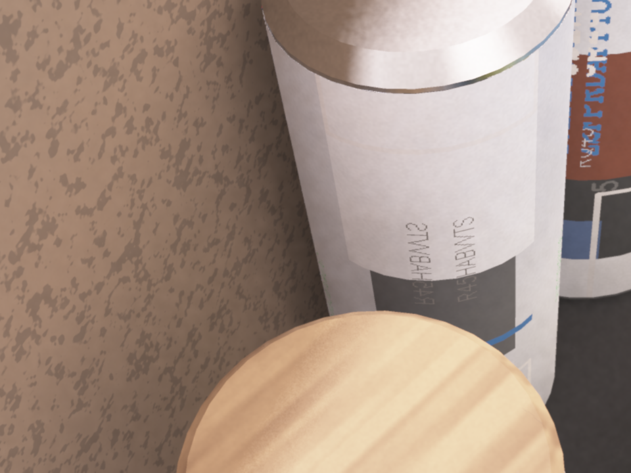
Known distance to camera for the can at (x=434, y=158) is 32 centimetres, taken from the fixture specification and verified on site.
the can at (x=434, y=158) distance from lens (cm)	32
